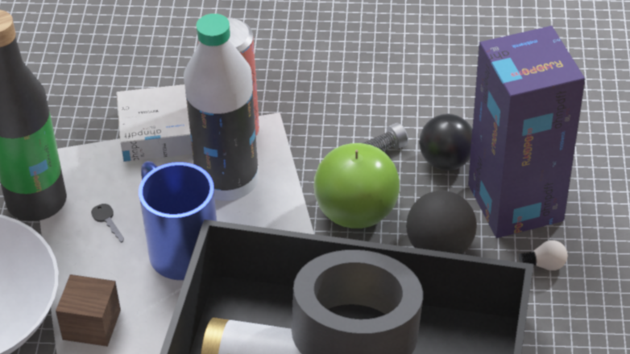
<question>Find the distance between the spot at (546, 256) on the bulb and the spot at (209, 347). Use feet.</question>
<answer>1.1 ft</answer>
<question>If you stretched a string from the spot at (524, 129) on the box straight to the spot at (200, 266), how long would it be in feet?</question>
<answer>1 ft</answer>
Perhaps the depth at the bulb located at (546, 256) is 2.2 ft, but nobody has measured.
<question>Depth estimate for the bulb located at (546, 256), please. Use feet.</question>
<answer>4.7 ft</answer>
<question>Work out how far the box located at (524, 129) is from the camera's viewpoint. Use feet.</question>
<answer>4.5 ft</answer>
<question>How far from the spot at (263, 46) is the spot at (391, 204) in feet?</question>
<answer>1 ft</answer>
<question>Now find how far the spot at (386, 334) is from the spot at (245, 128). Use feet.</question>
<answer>0.9 ft</answer>
